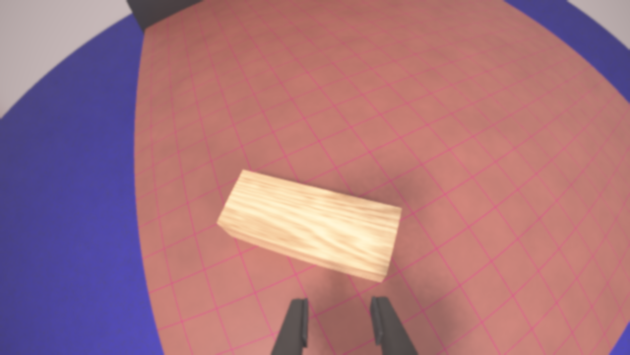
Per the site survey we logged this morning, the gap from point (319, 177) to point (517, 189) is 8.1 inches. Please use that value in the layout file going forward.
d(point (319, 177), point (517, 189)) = 8.1 inches
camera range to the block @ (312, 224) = 8.2 inches
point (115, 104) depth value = 66.5 inches
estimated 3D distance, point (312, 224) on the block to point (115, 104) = 86.8 inches
